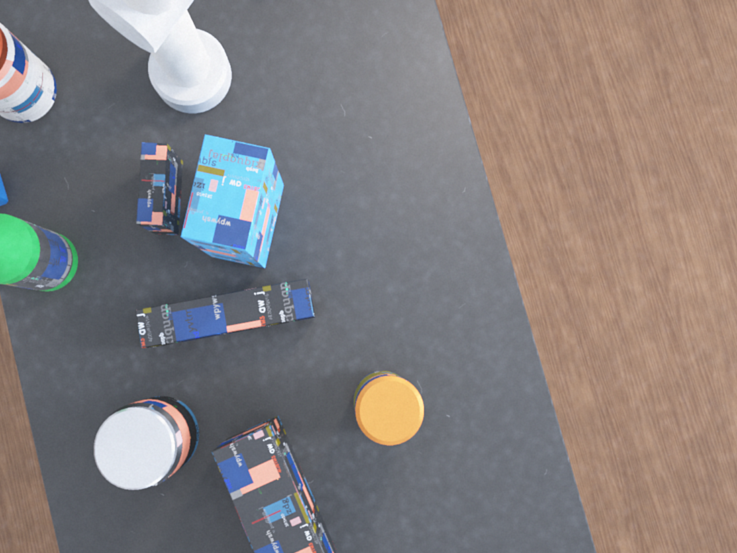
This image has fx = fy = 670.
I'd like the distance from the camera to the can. The camera is 64.7 centimetres from the can.
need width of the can Just about 6.6 centimetres.
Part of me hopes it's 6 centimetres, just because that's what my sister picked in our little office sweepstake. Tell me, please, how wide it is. About 6.6 centimetres across.
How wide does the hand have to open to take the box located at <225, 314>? I'd put it at 4.3 centimetres.
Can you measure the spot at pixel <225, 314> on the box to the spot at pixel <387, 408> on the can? Looks like 21.2 centimetres.
